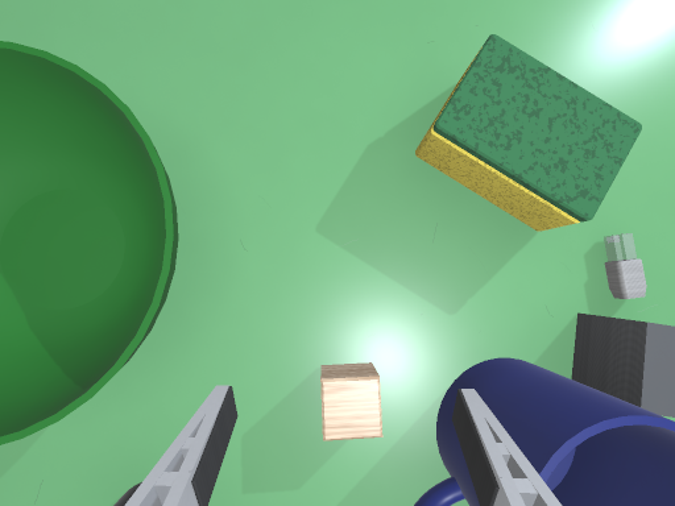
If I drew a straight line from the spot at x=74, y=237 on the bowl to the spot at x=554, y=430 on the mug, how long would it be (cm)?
Taking depth into account, the spot at x=74, y=237 on the bowl and the spot at x=554, y=430 on the mug are 24cm apart.
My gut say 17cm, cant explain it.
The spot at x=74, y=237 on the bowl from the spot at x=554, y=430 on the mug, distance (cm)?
In the real scene, the spot at x=74, y=237 on the bowl and the spot at x=554, y=430 on the mug are separated by 24cm, point to point.
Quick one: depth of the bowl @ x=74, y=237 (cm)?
The bowl @ x=74, y=237 is at a depth of 18.3cm.
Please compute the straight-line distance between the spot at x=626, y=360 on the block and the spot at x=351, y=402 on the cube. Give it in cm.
The direct distance between the spot at x=626, y=360 on the block and the spot at x=351, y=402 on the cube works out to 13.3cm.
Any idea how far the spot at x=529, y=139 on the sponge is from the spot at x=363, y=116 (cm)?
From the spot at x=529, y=139 on the sponge to the spot at x=363, y=116 it is 9cm.
